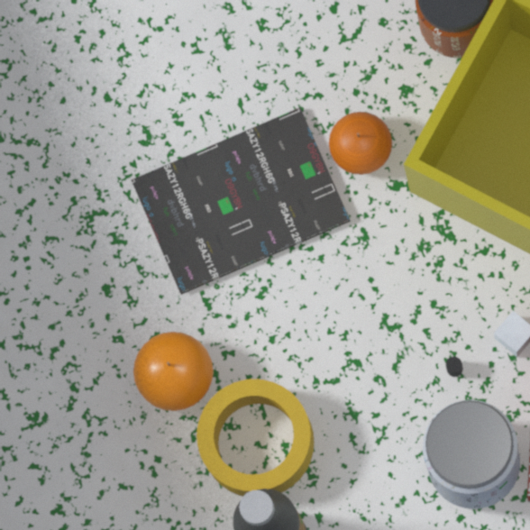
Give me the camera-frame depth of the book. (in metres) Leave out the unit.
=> 3.8
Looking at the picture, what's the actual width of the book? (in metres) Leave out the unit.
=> 0.12
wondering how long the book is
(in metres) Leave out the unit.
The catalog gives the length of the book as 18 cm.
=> 0.18
